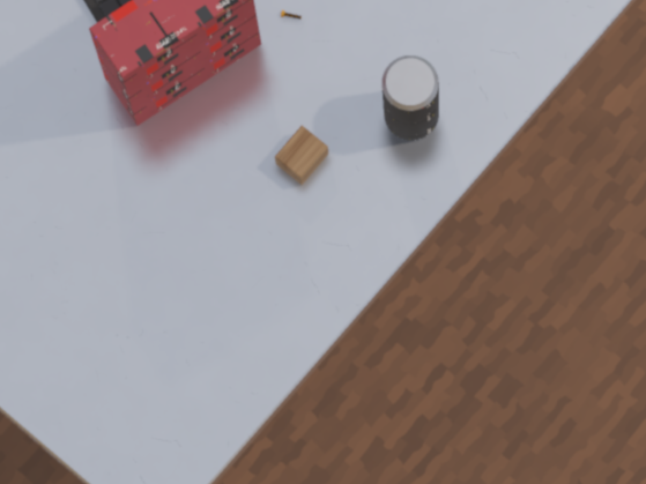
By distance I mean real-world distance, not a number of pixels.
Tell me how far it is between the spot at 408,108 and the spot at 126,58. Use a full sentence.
The distance from the spot at 408,108 to the spot at 126,58 is 27 cm.
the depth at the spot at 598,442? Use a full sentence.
The spot at 598,442 has a depth from the camera of 500 cm.
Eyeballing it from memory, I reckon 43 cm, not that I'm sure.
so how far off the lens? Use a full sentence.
In camera coordinates, the spot at 598,442 has a depth of 500 cm.
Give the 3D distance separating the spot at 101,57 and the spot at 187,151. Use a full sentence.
The vector from the spot at 101,57 to the spot at 187,151 has a length of 16 cm.
